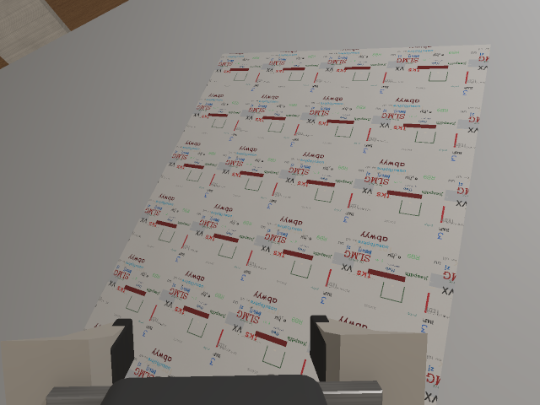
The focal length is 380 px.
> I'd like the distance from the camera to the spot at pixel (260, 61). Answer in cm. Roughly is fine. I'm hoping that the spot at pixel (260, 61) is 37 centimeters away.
33 centimeters
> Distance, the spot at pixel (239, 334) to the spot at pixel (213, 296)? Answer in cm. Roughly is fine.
3 centimeters
